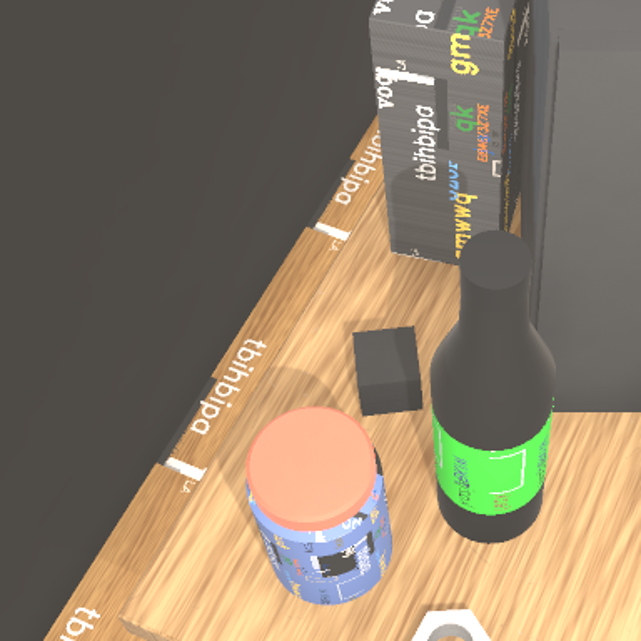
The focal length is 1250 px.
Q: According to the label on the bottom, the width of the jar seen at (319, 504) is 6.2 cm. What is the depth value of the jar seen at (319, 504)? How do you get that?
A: Physical size = 6.2 cm (as stated)
Endpoints: (255, 514), (384, 496)
Size in pixels = sqrt((384 - 255)^2 + (514 - 496)^2) = 130 px
Distance = focal length * physical size / size in pixels = 1250 * 6.2 / 130 = 59.6 cm
